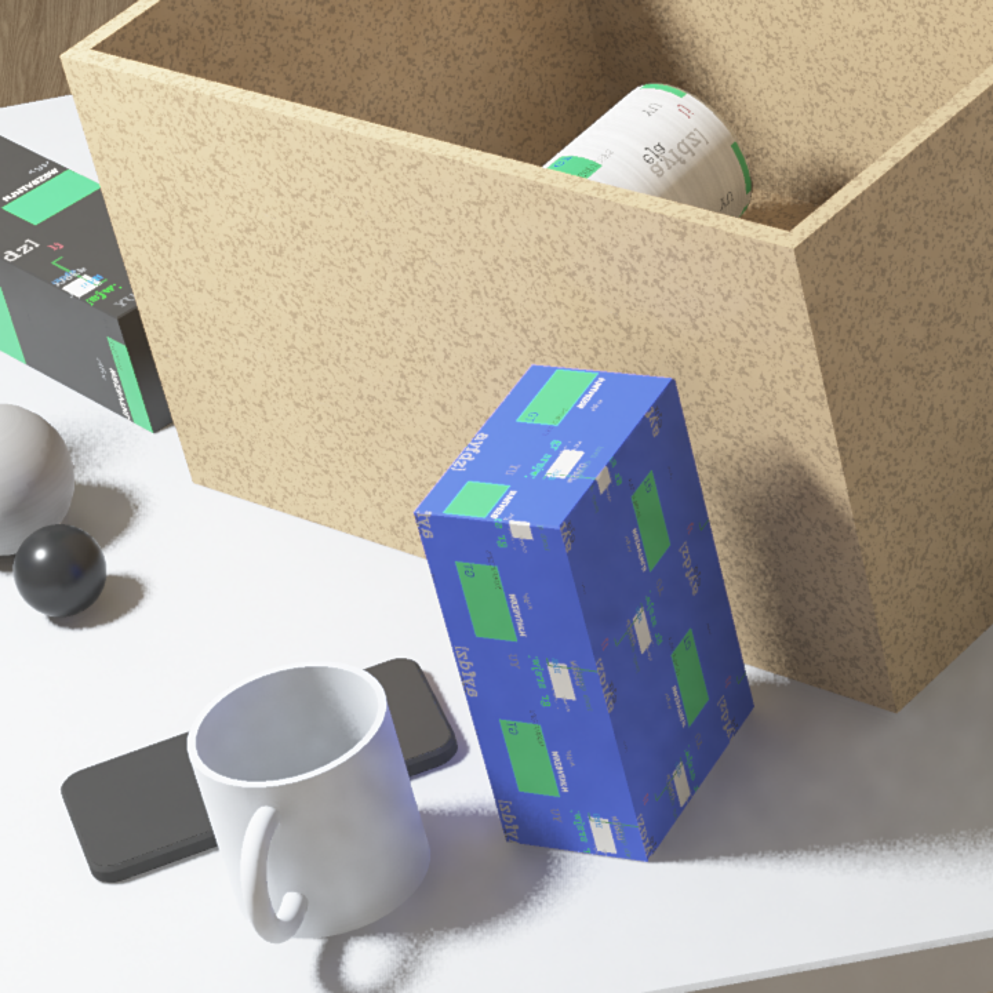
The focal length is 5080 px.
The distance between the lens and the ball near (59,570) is 215 centimetres.
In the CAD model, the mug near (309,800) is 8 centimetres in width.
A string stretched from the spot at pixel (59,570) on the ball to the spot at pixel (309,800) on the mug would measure 29 centimetres.
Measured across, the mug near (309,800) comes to 8 centimetres.
